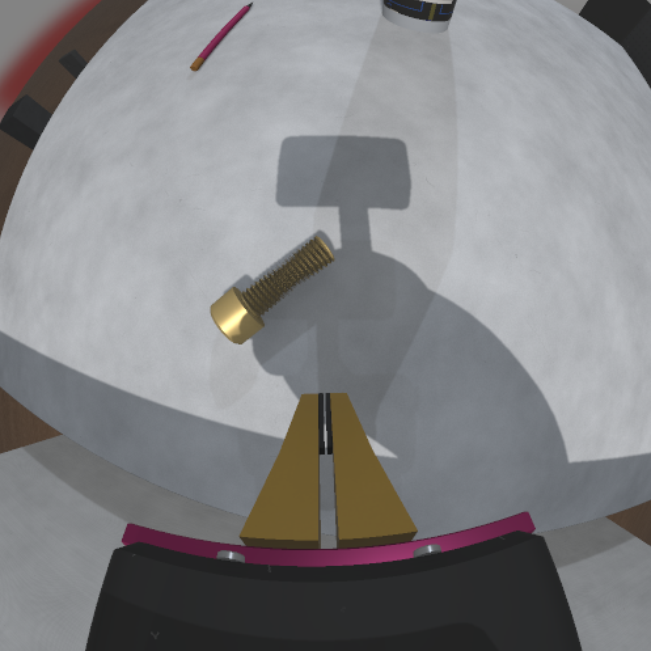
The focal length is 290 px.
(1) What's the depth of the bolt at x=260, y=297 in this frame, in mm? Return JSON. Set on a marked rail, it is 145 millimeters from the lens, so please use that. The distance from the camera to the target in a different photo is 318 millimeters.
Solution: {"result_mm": 145}
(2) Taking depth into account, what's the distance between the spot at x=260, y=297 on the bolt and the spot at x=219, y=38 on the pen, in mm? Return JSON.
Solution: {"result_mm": 286}
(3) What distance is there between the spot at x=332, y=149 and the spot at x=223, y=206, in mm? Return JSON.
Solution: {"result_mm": 80}
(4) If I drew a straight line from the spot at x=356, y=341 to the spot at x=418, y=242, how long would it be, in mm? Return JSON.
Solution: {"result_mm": 69}
